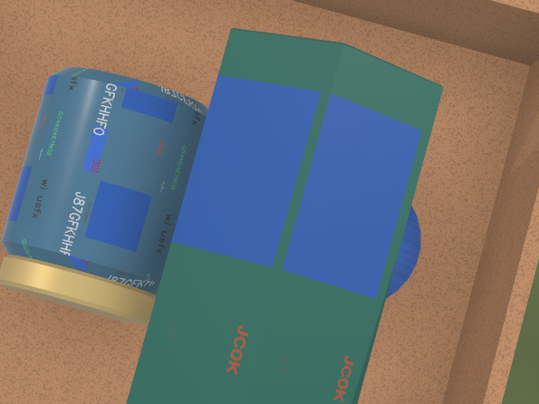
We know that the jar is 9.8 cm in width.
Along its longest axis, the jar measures 13.9 cm.
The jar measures 9.8 cm across.
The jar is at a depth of 121.7 cm.
